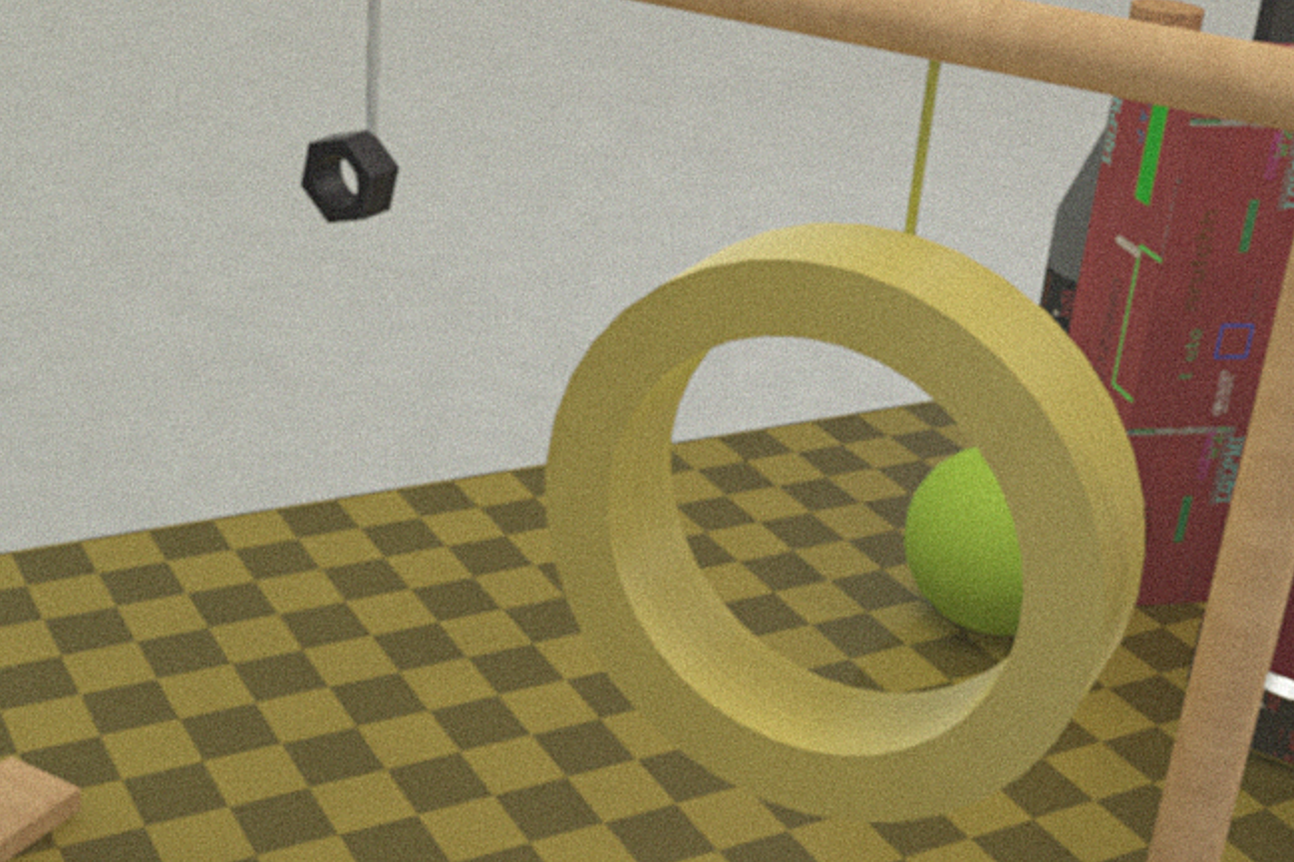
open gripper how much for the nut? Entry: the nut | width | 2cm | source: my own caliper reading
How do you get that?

Real span = 2.0 cm (your figure)
No estimate is needed, so the answer is 2.0 cm.
